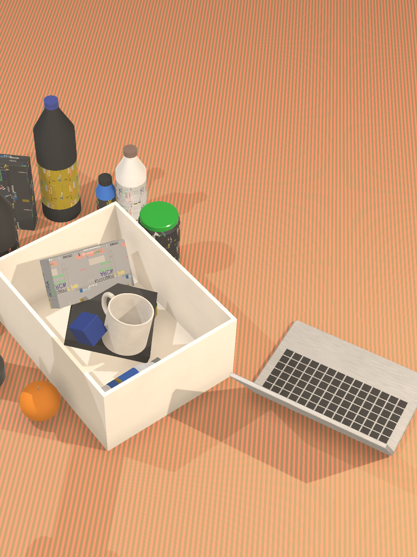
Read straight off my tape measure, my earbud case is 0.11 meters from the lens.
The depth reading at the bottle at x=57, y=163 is 2.18 meters.
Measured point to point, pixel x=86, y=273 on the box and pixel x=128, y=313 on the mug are 0.12 meters apart.
